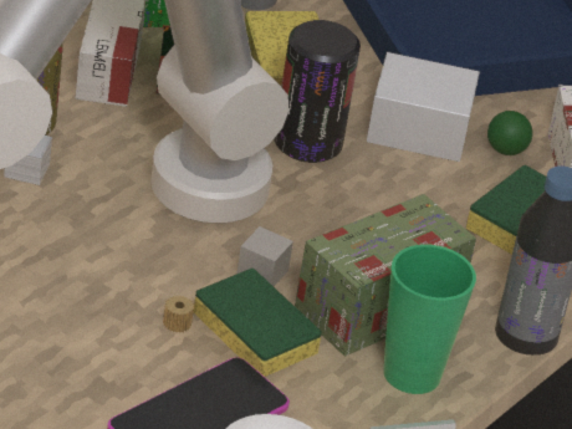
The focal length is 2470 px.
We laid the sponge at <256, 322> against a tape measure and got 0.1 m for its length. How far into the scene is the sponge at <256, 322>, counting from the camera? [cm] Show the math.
Actual size ~ 10.0 cm (your figure)
Opposite edges: (215, 283), (298, 361)
Size in pixels = sqrt((298 - 215)**2 + (361 - 283)**2) = 114 px
Depth = focal length * actual size / size in pixels = 2470 * 10.0 / 114 = 216.7 cm
